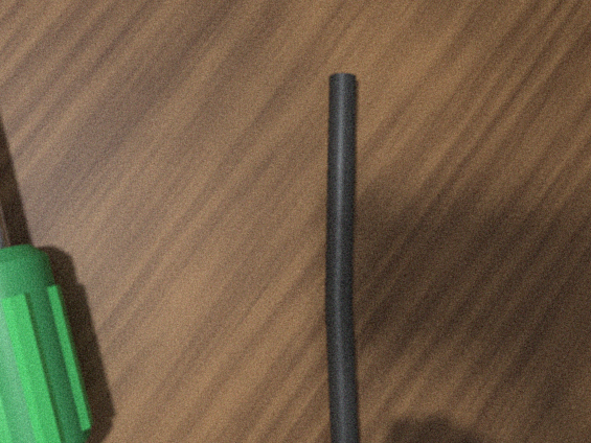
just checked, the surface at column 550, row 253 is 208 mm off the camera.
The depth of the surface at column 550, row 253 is 208 mm.
